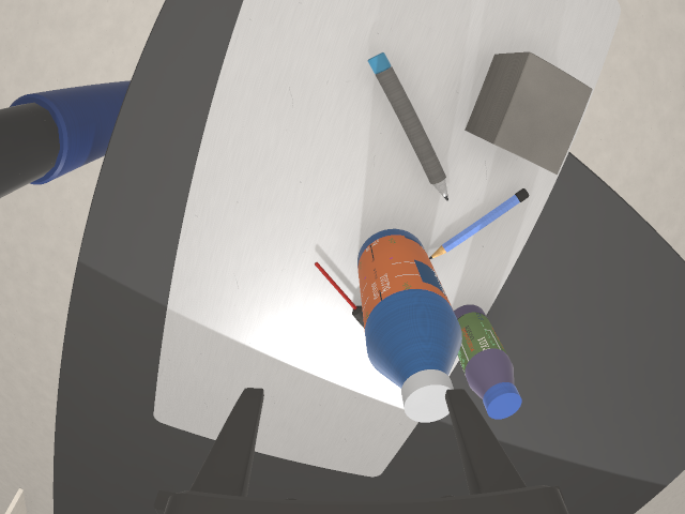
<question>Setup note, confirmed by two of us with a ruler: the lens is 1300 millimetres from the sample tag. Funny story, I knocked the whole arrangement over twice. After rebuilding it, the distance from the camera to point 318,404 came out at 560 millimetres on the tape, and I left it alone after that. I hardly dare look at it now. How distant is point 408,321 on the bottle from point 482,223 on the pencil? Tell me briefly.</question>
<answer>It comes to 191 millimetres.</answer>
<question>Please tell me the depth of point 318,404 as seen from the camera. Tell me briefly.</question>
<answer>Depth: 560 millimetres.</answer>
